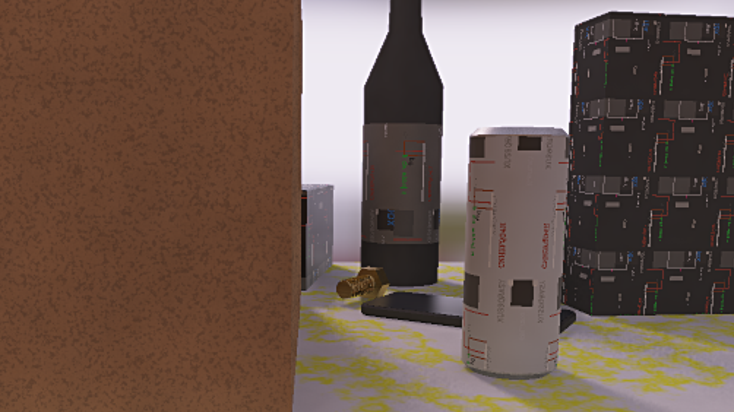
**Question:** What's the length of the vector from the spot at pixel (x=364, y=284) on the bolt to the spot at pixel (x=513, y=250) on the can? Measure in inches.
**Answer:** 9.3 inches

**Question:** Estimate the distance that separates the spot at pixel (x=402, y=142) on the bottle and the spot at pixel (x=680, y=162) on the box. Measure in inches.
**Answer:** 9.1 inches

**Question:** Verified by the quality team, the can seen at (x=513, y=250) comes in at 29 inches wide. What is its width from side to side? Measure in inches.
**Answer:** I think there's been a mix-up: it looks like 2 inches, not 29 inches.

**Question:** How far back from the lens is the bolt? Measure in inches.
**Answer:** 23.9 inches

